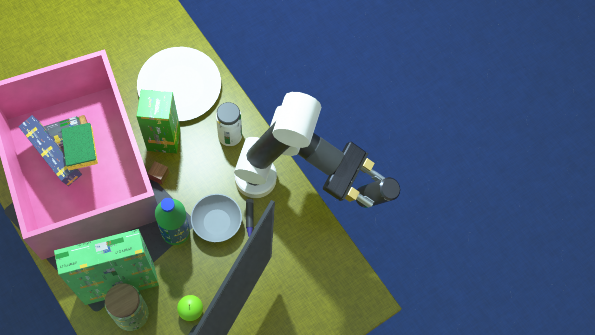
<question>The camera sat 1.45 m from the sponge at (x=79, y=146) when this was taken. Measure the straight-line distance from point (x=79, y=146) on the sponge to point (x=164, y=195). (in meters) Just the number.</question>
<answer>0.19</answer>
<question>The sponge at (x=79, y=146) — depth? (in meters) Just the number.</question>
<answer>1.45</answer>
